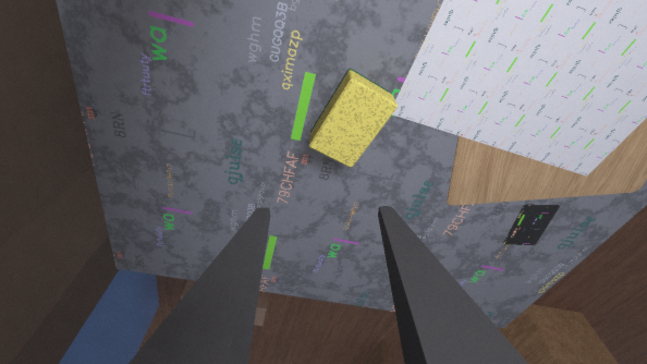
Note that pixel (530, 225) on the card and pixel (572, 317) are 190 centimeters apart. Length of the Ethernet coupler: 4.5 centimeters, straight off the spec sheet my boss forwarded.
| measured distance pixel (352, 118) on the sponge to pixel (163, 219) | 34 centimeters. |
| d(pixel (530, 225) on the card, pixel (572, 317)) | 190 centimeters. |
